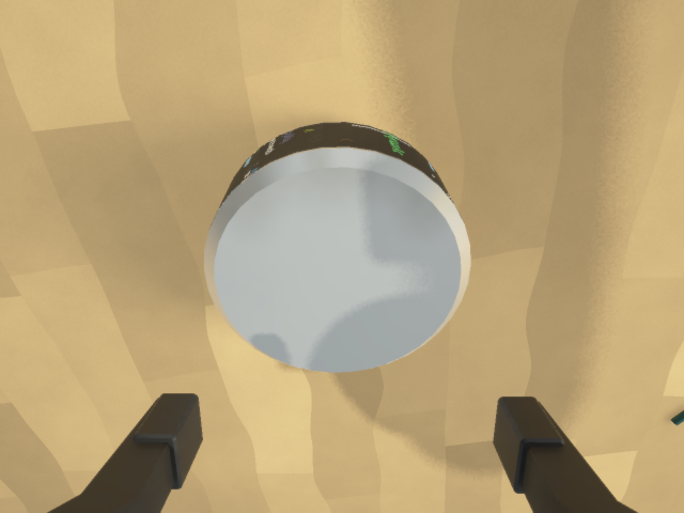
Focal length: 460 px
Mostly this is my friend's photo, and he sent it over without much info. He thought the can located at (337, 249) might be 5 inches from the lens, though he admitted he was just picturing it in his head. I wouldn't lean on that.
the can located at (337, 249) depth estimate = 5.4 inches
